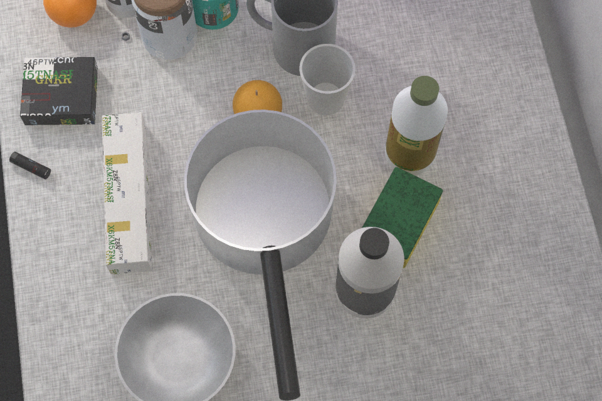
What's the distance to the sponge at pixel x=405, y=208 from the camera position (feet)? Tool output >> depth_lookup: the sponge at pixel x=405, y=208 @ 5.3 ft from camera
5.3 ft
